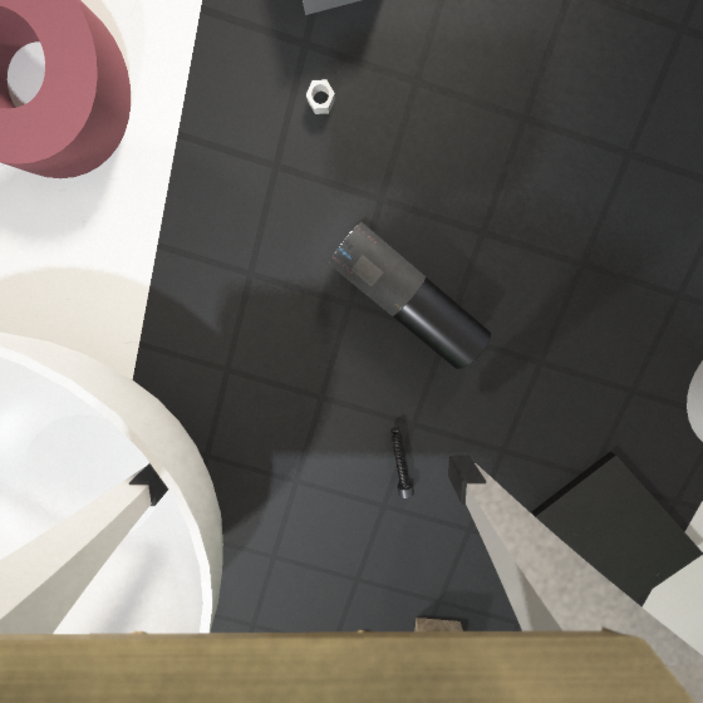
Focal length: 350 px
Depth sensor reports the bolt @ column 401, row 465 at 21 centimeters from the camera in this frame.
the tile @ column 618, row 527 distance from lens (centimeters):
21.9
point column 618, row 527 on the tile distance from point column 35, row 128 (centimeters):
38.4
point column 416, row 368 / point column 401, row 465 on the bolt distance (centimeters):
5.9
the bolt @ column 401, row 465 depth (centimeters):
21
